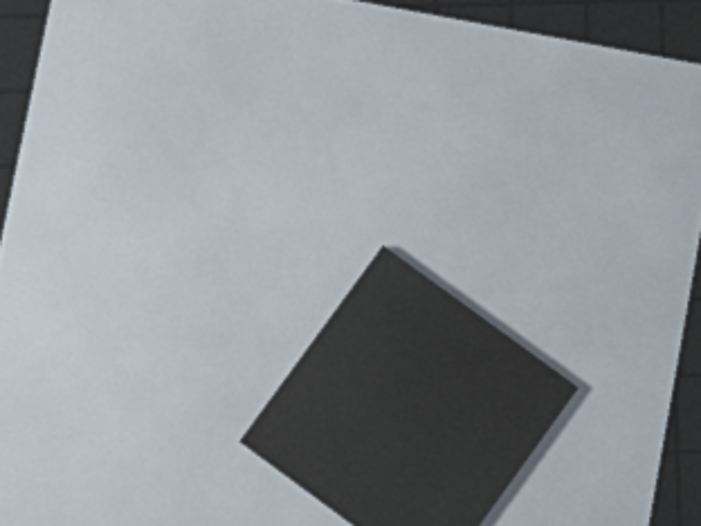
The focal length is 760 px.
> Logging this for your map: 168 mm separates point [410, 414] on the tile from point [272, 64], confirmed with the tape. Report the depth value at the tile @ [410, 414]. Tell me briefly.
Depth: 330 mm.
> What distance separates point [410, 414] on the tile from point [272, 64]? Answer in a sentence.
I get 168 mm.
